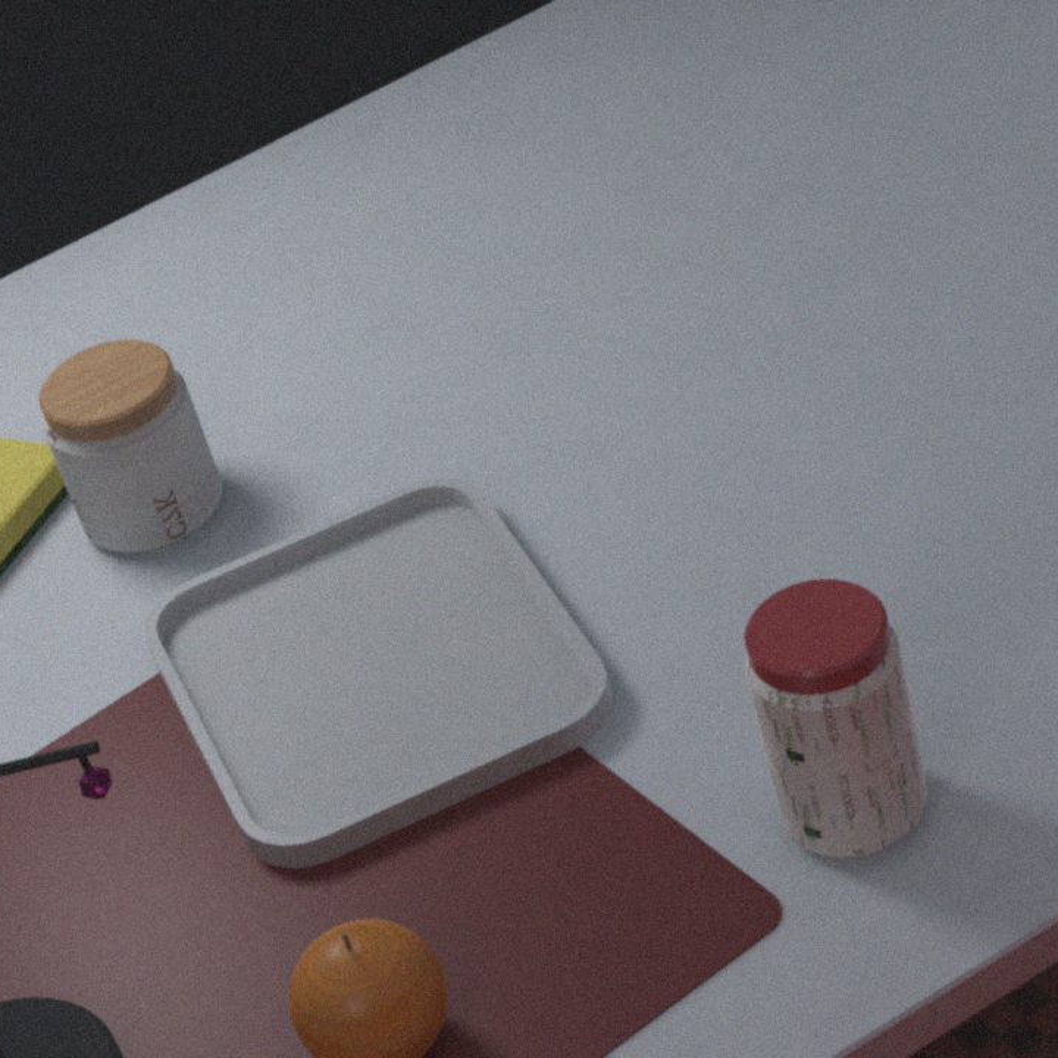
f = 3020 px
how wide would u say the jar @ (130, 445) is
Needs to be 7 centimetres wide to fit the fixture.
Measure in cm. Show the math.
Depth ≈ 170.6 cm
Opposite edges: (60, 474), (198, 418)
Size in the image = √((198 − 60)² + (474 − 418)²) = 149 px
Actual size = depth × size in the image / focal length = 170.6 × 149 / 3020 = 8.4 cm
